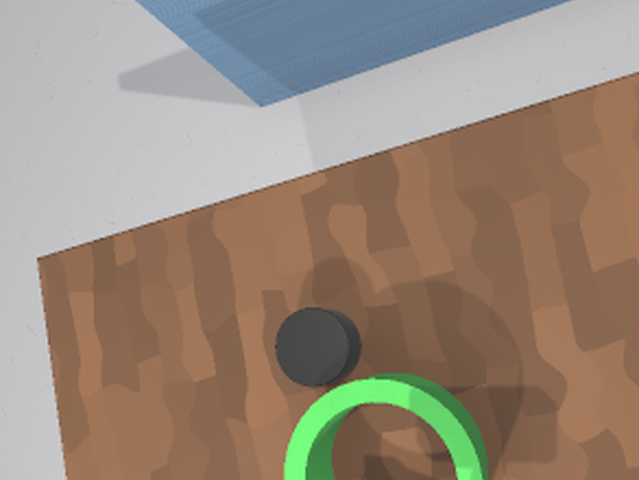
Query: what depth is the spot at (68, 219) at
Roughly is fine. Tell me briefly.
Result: The spot at (68, 219) sits about 119 centimetres away.
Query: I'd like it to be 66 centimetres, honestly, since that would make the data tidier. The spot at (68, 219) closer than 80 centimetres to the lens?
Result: Nope.
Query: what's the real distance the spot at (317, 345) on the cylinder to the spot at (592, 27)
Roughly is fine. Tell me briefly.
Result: About 82 centimetres.
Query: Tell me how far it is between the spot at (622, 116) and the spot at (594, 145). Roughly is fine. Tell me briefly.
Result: The distance is about 2 centimetres.
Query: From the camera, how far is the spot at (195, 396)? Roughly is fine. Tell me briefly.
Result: 40 centimetres or so.
